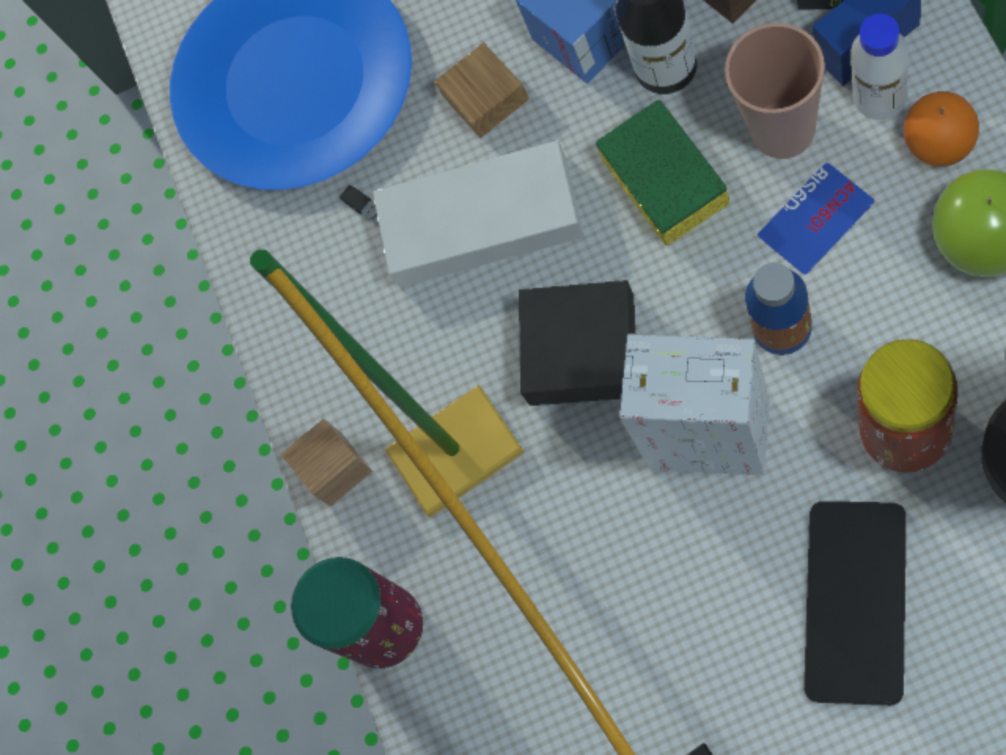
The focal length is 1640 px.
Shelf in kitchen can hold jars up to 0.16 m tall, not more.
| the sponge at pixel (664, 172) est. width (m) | 0.07 |
